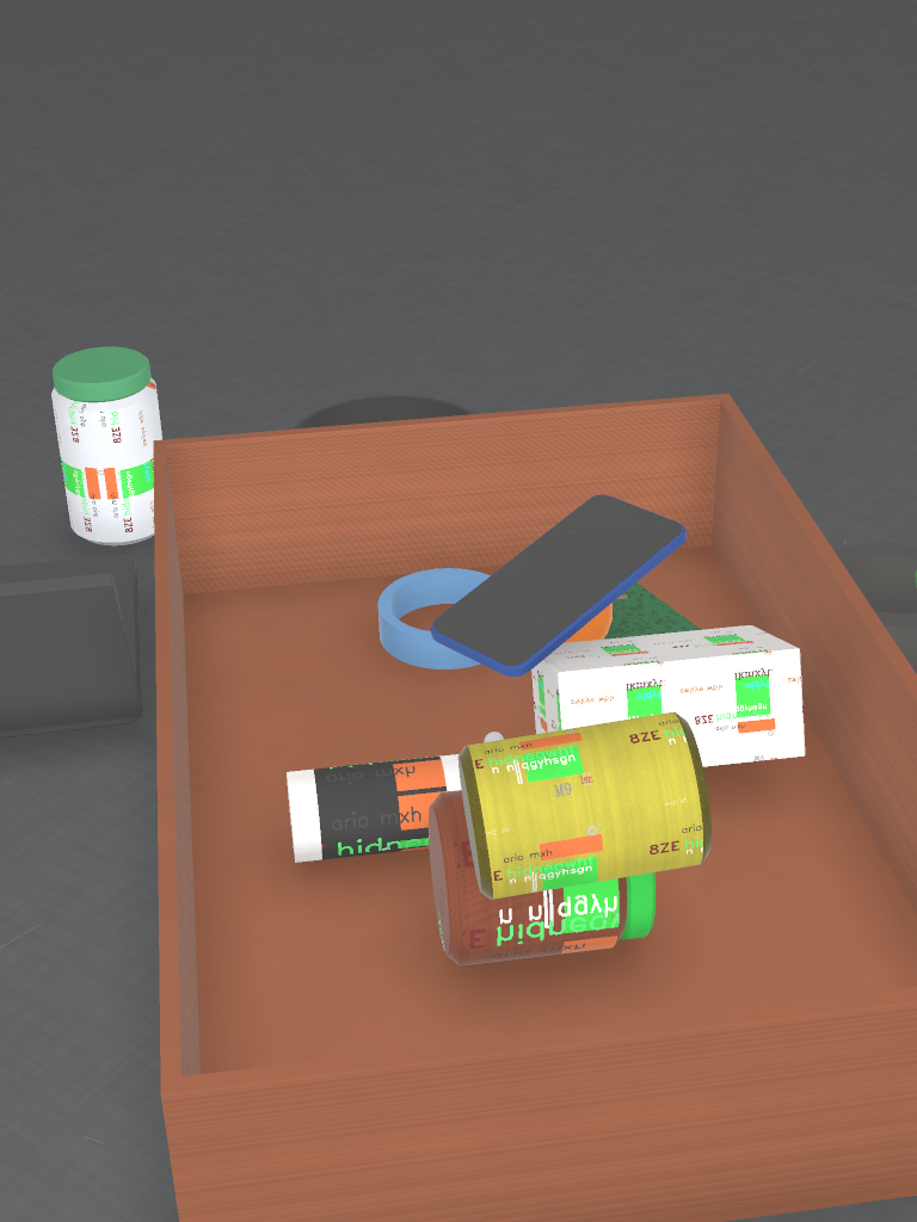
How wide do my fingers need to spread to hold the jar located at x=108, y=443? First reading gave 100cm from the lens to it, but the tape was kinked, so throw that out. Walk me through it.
Depth ≈ 132.2 cm
Edges: (59, 453), (161, 439)
Size in pixels = √((161 - 59)² + (453 - 439)²) = 103 px
Focal length ≈ 1820 px
True size = depth · size in pixels / focal length = 132.2 · 103 / 1820 = 7.5 cm
